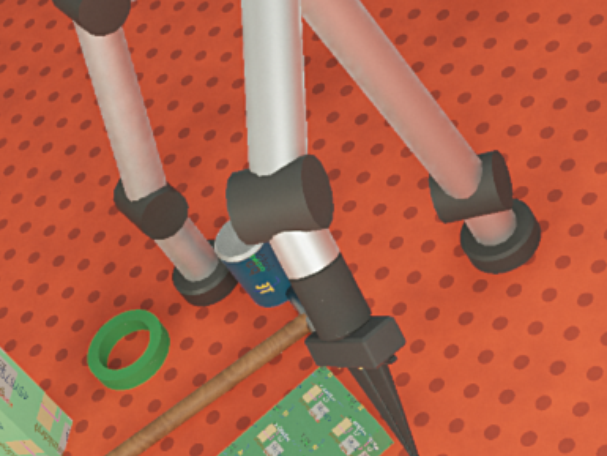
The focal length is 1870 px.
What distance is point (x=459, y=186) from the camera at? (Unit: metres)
2.13 metres
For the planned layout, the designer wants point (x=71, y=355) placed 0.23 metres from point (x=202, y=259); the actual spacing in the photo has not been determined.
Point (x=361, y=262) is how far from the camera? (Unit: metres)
2.35 metres
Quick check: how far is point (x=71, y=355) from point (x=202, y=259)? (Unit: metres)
0.24 metres
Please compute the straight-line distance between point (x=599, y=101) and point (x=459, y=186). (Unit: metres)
0.3 metres
